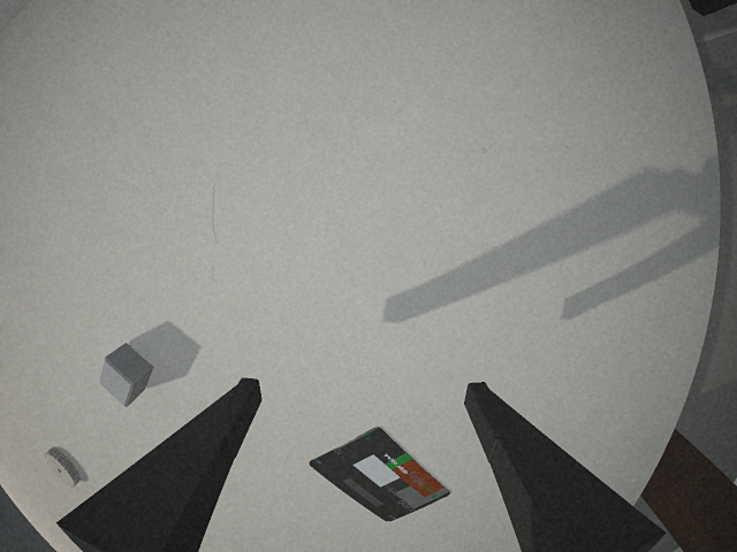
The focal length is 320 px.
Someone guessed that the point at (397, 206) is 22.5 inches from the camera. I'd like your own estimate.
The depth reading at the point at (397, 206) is 5.4 inches.
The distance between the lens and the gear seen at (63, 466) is 6.9 inches.
